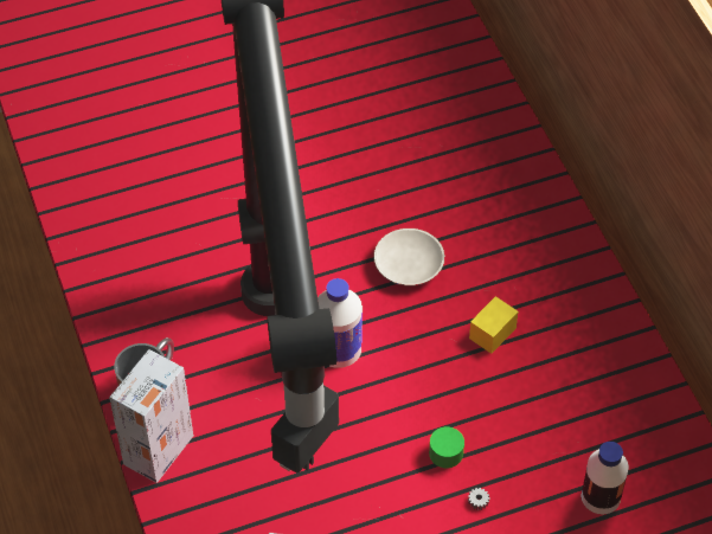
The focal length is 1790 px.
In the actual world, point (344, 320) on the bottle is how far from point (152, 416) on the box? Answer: 0.3 m
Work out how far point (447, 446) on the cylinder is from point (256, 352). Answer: 0.31 m
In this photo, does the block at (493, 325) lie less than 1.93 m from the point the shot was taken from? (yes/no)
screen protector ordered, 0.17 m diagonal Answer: No
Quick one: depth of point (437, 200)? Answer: 2.67 m
